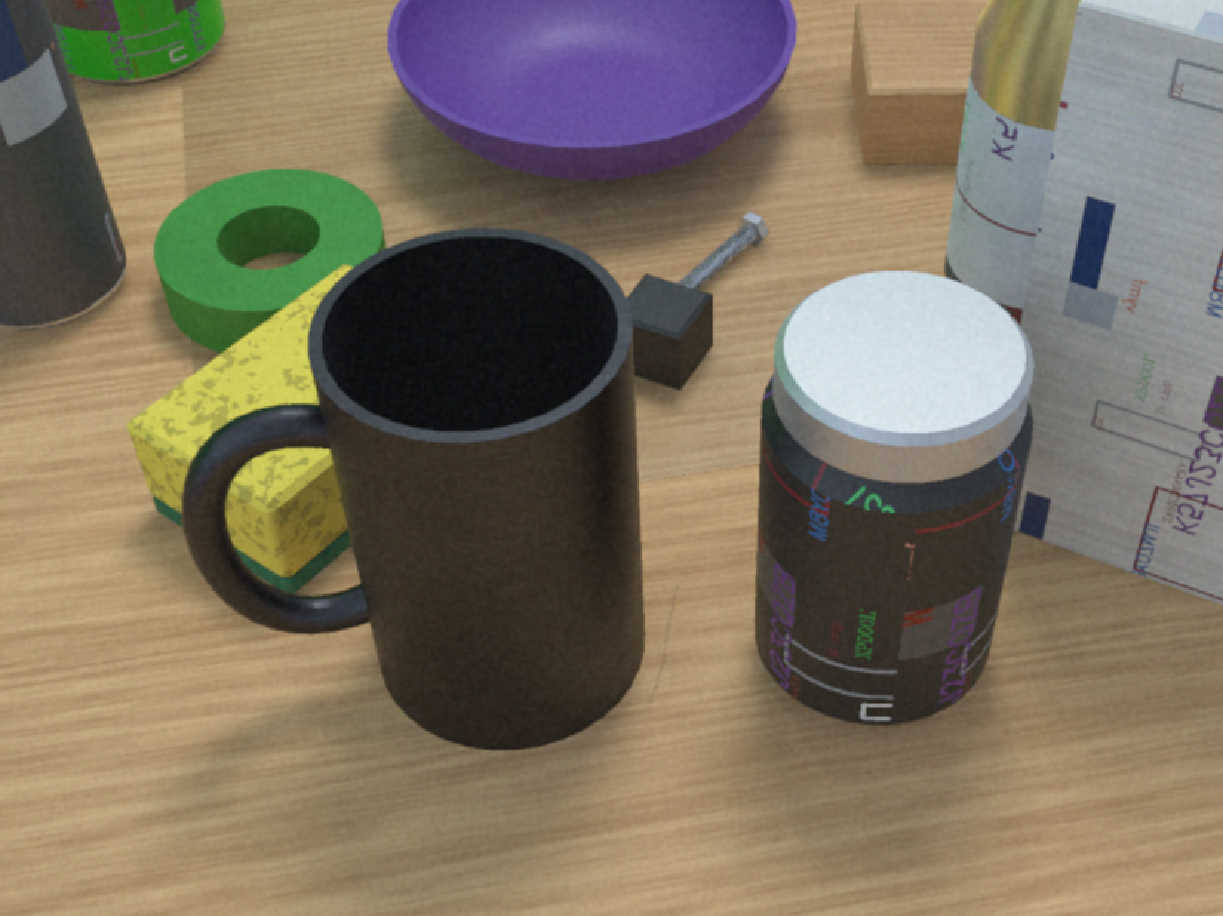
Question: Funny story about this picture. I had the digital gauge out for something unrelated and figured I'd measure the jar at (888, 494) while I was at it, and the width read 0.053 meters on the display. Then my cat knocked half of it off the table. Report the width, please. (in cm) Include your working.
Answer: True span = 5.3 cm (as stated)
There's nothing to calculate: the width is 5.3 cm.
